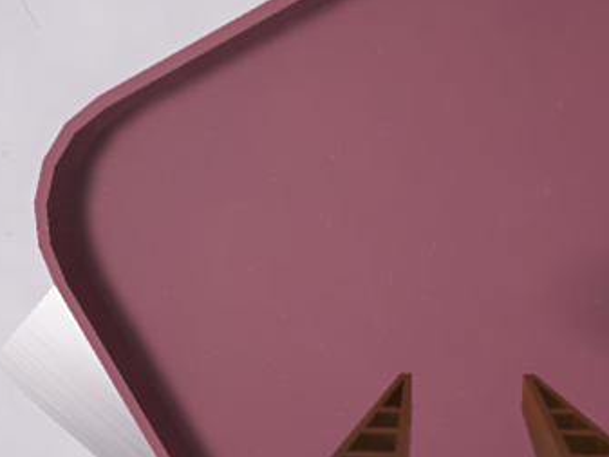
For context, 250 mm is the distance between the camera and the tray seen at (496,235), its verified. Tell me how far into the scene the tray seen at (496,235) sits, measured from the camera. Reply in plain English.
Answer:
It's 250 mm.
